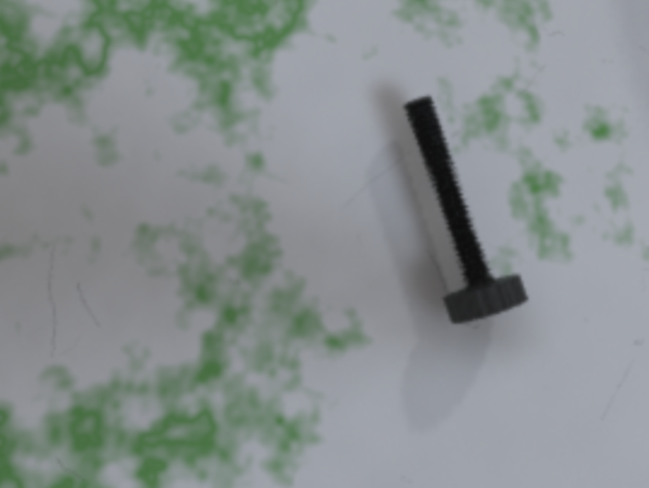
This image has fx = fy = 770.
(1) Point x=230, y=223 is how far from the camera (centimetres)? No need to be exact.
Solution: 14 centimeters
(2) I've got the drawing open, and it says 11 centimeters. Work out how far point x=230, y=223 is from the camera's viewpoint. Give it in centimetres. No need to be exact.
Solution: 11 centimeters
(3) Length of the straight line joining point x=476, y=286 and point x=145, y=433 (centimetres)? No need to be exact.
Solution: 5 centimeters
